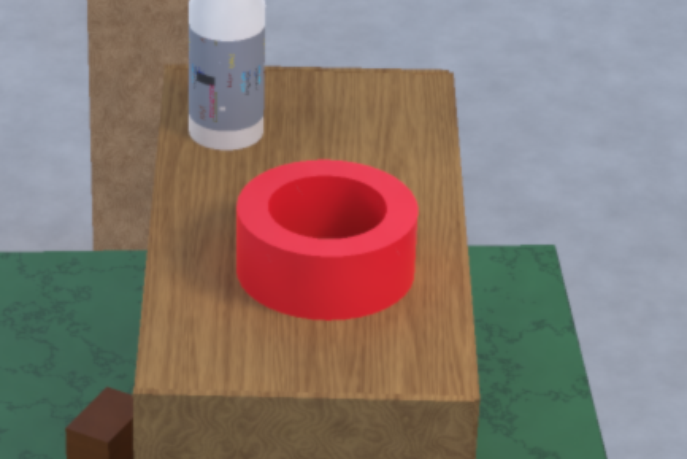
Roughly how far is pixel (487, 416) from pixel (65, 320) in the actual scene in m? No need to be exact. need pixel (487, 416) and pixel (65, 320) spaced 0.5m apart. 0.3m
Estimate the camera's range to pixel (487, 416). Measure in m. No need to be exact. 2m
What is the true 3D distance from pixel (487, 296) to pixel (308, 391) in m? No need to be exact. 0.5m
